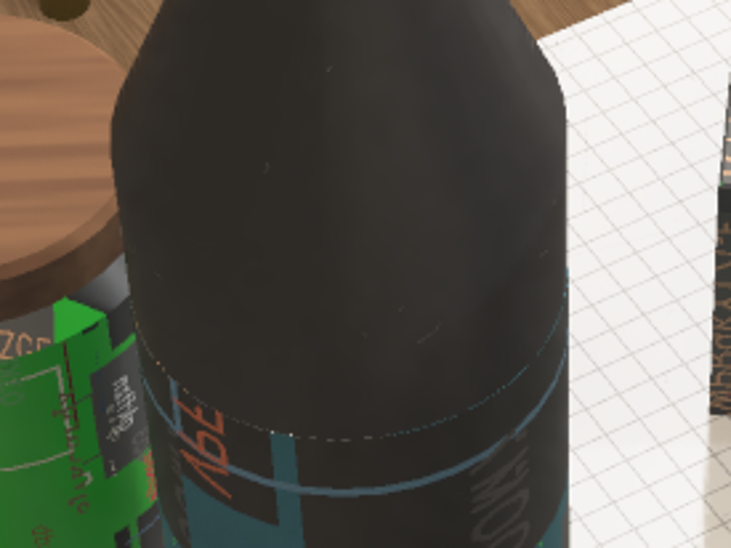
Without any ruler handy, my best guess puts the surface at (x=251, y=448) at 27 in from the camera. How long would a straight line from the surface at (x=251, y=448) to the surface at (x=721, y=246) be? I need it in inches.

7 in.

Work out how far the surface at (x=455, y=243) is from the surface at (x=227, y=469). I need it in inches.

3 in.

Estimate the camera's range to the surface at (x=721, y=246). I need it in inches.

30 in.

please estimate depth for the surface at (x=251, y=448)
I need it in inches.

24 in.

